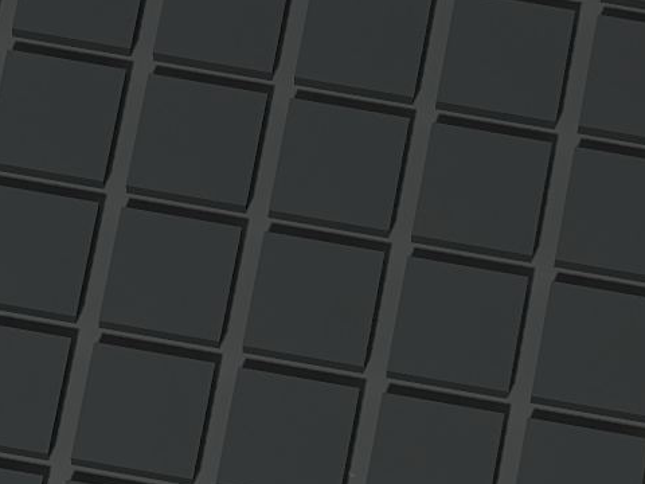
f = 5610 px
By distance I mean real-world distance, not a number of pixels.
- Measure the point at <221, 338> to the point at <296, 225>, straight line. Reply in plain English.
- Somewhere around 1.9 centimetres.
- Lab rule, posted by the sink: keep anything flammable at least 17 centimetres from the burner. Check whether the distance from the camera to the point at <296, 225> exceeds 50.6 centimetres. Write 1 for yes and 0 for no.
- 1
